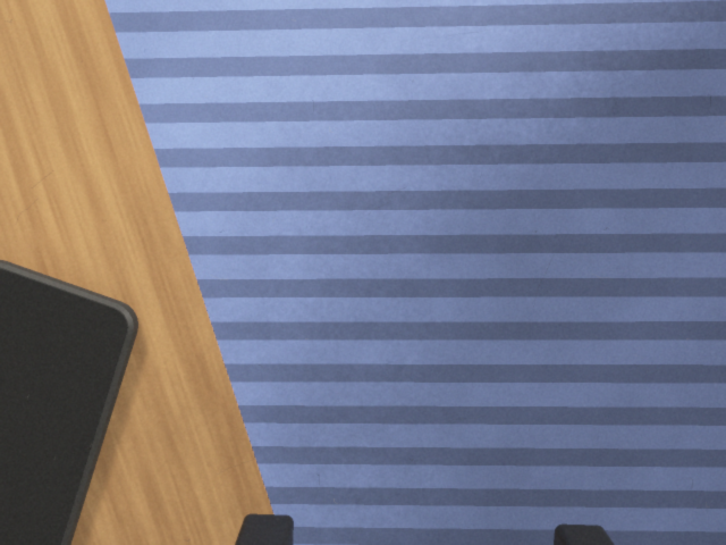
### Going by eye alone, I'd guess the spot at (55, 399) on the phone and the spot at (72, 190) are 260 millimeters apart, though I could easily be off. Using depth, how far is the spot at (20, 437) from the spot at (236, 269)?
~114 millimeters.

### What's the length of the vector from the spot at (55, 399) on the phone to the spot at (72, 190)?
~86 millimeters.

